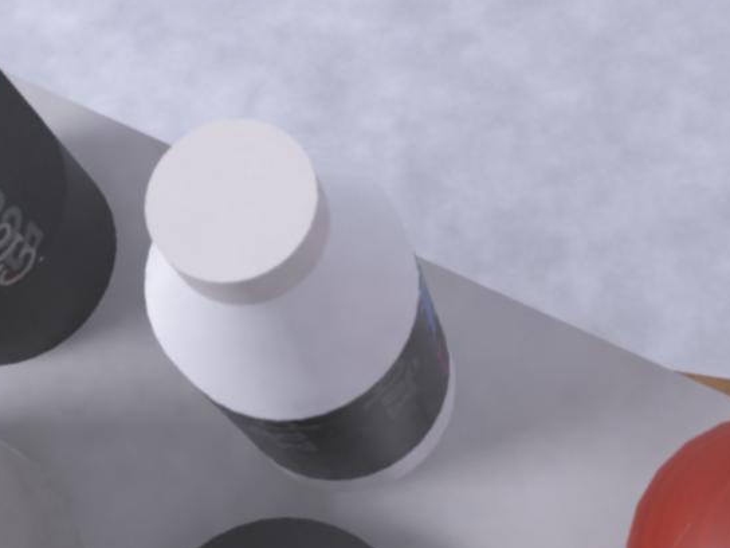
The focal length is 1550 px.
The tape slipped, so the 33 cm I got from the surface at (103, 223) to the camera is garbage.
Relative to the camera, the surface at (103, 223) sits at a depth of 40 cm.
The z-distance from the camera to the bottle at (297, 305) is 28 cm.
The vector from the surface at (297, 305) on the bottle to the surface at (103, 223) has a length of 13 cm.
